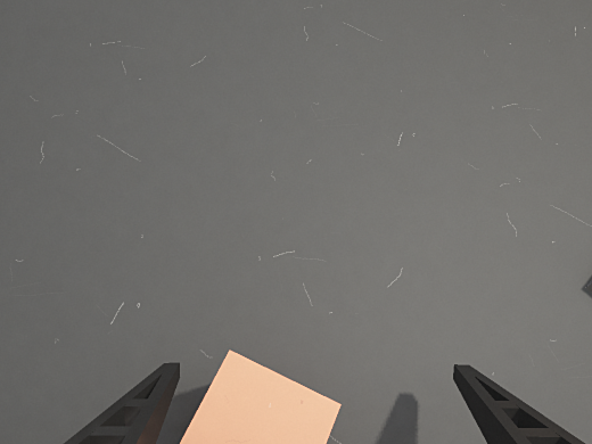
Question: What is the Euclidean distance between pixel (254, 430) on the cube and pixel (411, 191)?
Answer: 13.1 cm.

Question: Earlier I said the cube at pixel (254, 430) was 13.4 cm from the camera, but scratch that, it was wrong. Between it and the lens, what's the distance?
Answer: 13.5 cm.

